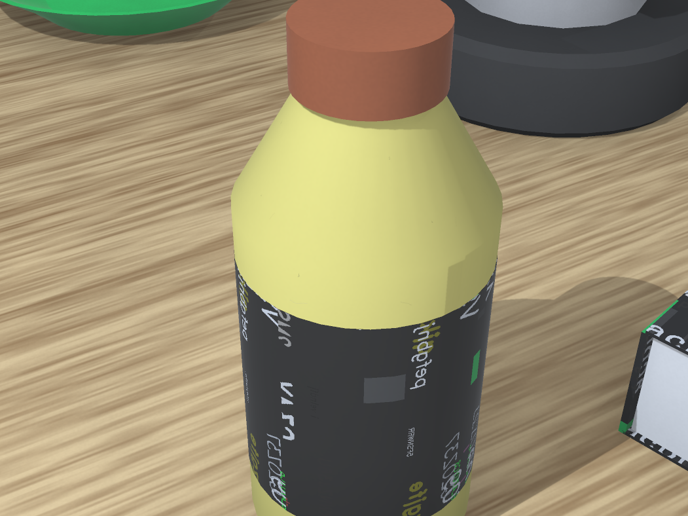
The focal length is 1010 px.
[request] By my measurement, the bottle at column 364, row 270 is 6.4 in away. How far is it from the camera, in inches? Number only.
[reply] 6.4
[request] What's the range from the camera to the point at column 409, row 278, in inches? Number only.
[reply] 6.5
